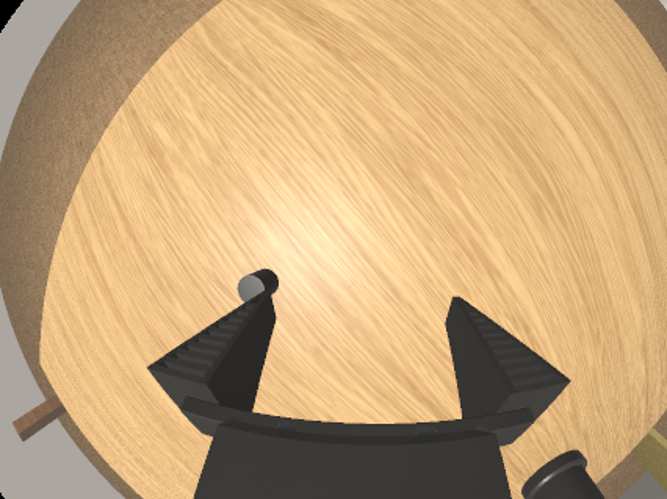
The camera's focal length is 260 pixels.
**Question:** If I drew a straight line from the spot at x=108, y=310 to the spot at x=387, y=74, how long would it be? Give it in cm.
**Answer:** 32.7cm

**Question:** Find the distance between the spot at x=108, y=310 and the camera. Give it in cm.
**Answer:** 20.1cm

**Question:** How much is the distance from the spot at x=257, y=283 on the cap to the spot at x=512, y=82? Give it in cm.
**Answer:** 22.2cm

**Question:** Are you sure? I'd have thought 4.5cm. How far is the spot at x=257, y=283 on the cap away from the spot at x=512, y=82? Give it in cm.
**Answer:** 22.2cm

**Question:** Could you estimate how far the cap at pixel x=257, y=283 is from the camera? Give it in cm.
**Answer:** 14.5cm

